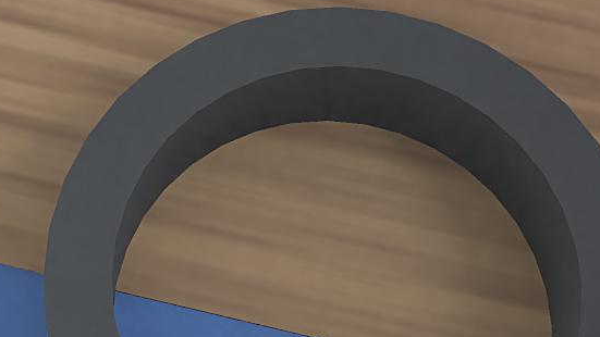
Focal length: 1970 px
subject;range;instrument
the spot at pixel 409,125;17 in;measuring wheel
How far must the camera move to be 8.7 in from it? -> 8.3 in
